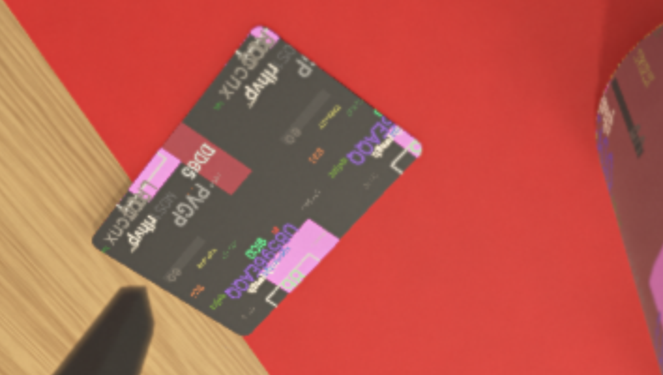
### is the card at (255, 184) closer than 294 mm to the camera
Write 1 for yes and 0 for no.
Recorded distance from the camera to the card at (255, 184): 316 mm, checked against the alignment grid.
0.

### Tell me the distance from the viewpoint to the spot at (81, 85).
306 mm.

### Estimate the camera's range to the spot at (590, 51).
281 mm.

